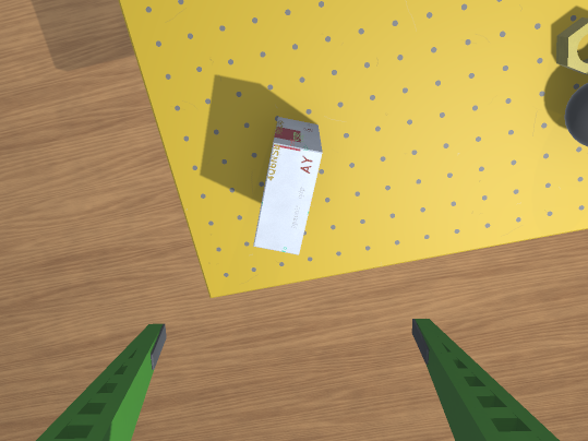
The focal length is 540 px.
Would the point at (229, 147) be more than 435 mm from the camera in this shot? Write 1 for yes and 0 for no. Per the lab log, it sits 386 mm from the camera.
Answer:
0
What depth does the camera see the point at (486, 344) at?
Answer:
Roughly 1255 mm
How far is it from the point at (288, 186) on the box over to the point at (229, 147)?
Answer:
Roughly 88 mm
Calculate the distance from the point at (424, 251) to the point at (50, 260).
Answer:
Roughly 1004 mm
